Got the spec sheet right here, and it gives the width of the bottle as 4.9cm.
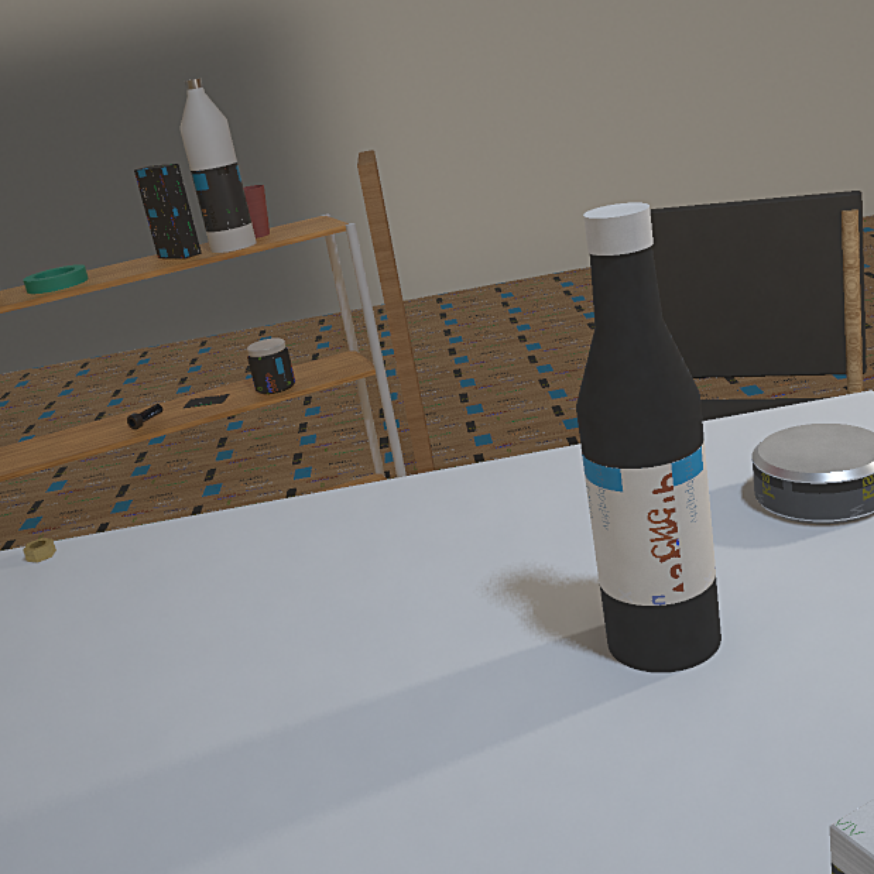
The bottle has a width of 4.9cm.
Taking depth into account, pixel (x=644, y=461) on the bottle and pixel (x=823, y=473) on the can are 16.4cm apart.
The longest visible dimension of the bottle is 19.7cm.
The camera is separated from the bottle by 41.2cm.
